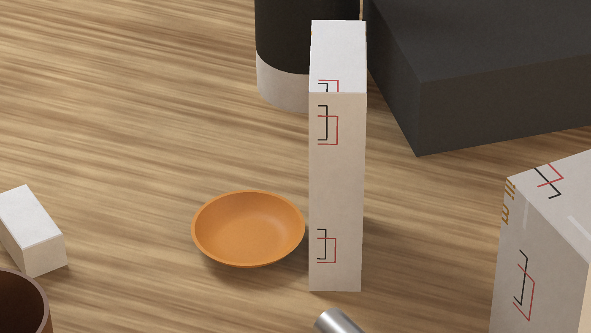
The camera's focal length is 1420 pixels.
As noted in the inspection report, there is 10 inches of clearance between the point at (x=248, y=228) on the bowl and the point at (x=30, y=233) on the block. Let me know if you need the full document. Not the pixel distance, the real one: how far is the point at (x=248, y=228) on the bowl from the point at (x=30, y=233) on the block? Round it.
10 inches.
